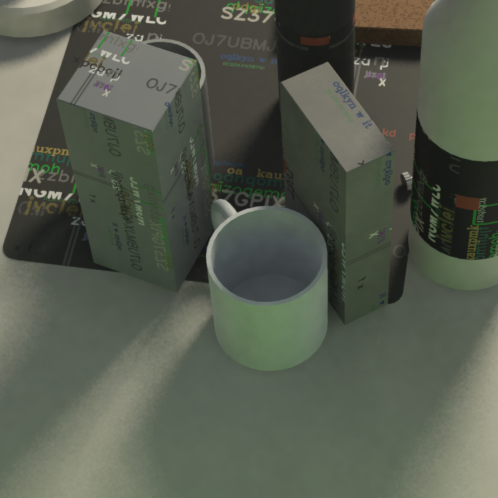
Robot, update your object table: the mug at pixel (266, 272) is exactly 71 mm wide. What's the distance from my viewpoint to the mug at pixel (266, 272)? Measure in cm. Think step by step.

True size = 7.1 cm (as stated)
Endpoints: (209, 284), (327, 284)
Size in the image = 327 - 209 = 118 px
Focal length ≈ 1530 px
Distance = focal length · true size / size in the image = 1530 · 7.1 / 118 = 92.1 cm
